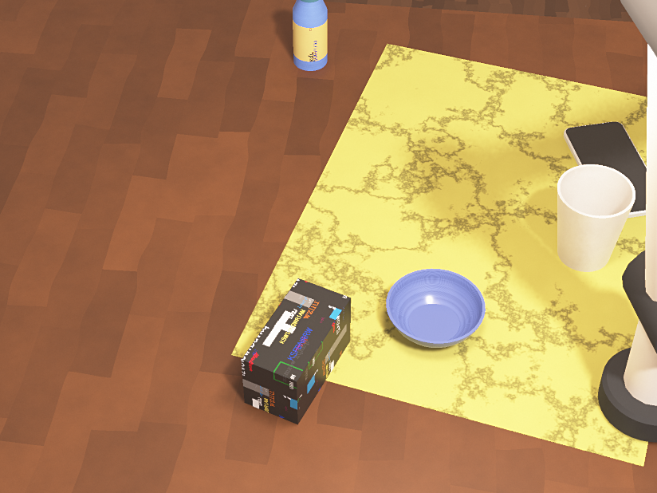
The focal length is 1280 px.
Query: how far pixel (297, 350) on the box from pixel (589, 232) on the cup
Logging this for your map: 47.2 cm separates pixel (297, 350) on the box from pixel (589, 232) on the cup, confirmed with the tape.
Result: 47.2 cm.
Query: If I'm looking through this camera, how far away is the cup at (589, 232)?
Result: 184.7 cm.
